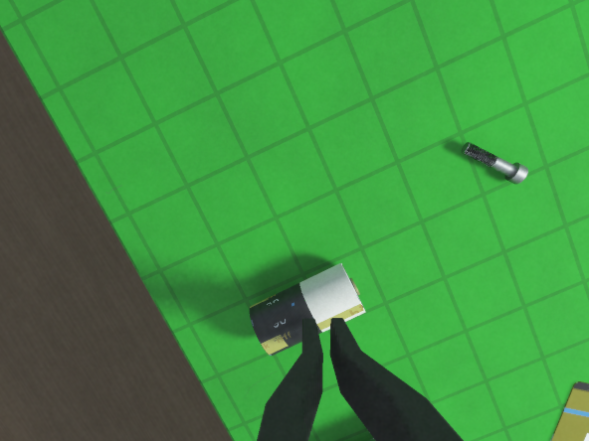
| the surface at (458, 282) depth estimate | 21.2 cm |
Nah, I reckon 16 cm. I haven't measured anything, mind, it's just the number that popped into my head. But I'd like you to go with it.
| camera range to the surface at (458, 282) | 21.2 cm |
